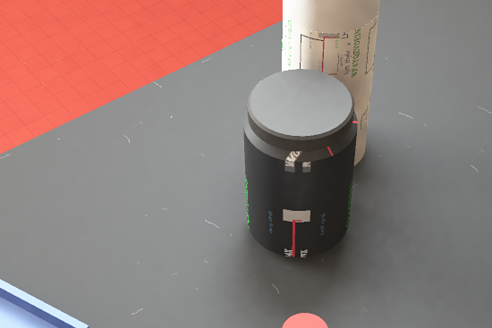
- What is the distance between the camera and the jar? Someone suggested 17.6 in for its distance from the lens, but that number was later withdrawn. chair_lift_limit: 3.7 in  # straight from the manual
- 26.4 in
